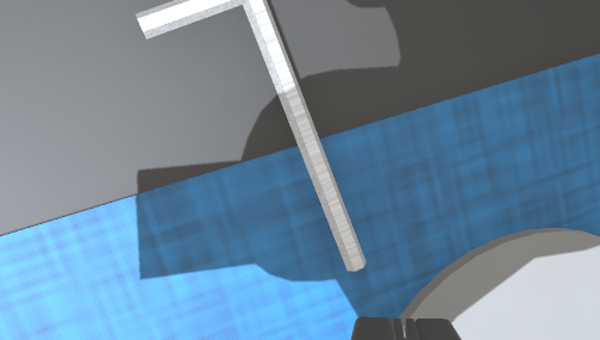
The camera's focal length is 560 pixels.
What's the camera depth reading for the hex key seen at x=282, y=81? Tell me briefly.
Close to 116 mm.
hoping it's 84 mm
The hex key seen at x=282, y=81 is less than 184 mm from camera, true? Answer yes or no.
Yes.
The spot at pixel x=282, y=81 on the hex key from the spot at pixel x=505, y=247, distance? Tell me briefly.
Around 67 mm, point to point.
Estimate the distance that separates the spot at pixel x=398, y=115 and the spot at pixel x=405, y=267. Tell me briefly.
Estimated: 36 mm.
